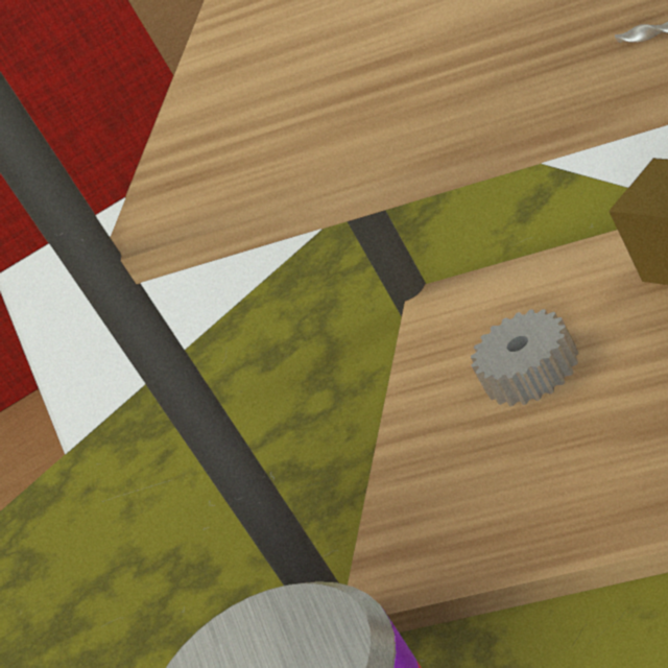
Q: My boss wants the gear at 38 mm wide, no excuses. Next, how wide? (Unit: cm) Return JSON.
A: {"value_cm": 3.4}
